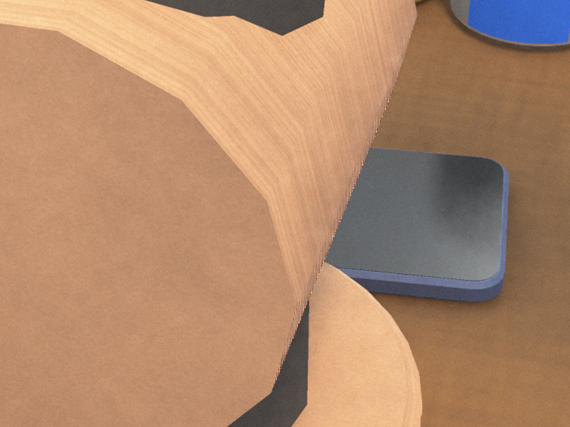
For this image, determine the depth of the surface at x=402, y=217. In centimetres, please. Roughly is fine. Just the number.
45
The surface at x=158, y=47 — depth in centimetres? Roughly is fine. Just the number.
24
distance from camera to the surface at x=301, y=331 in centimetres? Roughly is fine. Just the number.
32
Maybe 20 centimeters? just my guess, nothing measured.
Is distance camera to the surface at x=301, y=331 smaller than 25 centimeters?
no
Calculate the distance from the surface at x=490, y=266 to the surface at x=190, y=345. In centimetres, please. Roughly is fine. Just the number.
19
